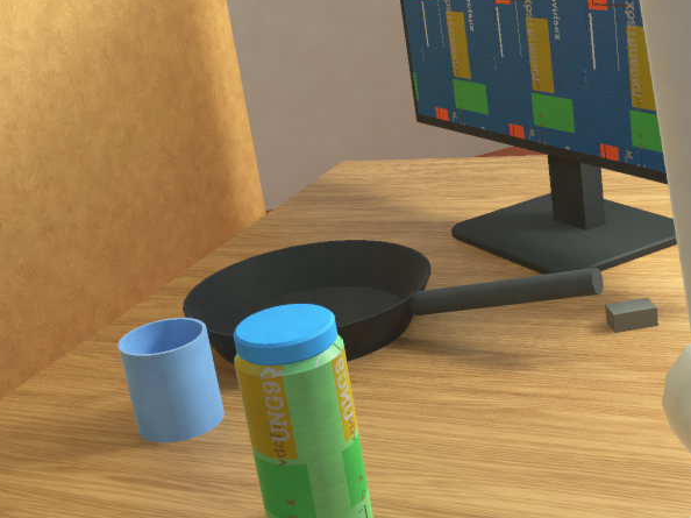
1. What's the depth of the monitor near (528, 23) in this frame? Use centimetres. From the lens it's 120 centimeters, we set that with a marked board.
120 cm
